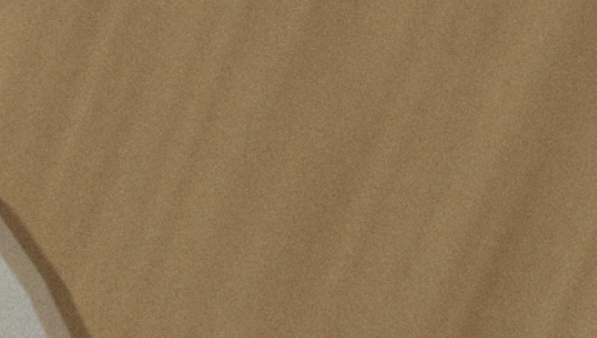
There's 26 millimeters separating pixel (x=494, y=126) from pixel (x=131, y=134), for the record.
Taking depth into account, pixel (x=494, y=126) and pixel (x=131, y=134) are 26 millimeters apart.
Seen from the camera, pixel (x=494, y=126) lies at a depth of 67 millimeters.
